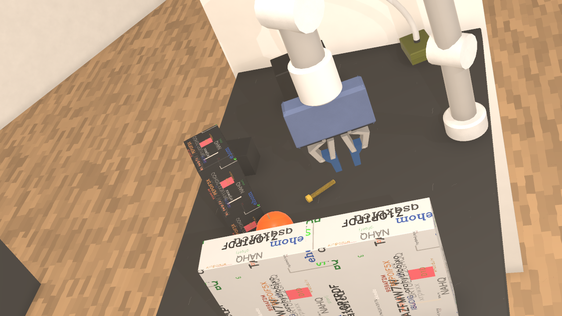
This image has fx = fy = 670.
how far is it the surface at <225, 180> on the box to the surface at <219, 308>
196 mm
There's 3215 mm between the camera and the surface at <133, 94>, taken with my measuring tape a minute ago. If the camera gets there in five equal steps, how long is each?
643 mm
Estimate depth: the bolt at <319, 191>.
1123 mm
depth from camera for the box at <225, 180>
1039 mm
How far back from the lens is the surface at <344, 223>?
806 mm
